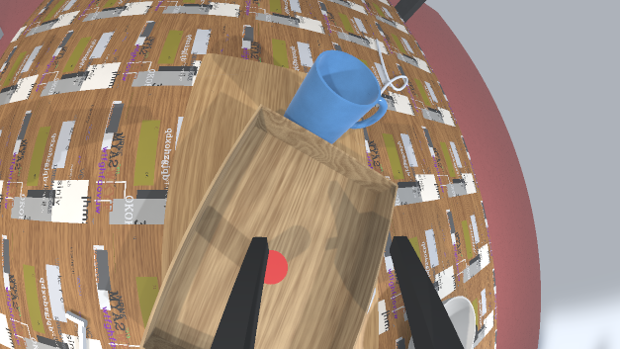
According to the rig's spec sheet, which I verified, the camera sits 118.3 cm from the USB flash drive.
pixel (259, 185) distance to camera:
24.9 cm.
